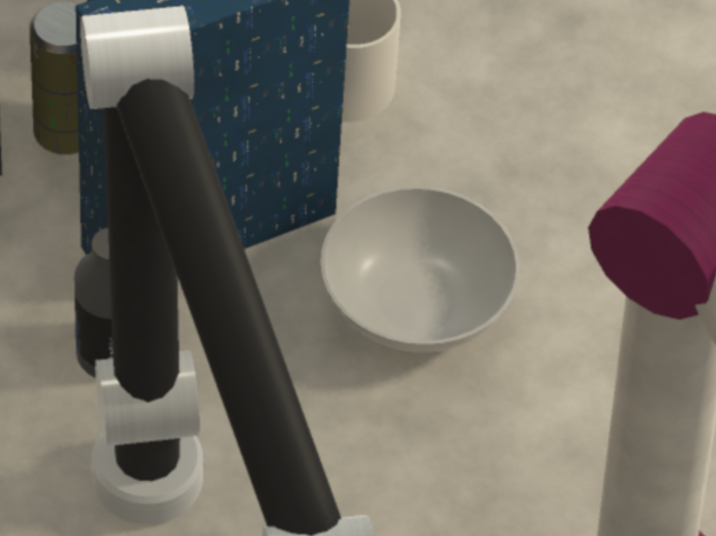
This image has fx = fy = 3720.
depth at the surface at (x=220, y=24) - 2.7 m
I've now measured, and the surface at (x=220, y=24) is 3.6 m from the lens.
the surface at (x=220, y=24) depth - 3.6 m
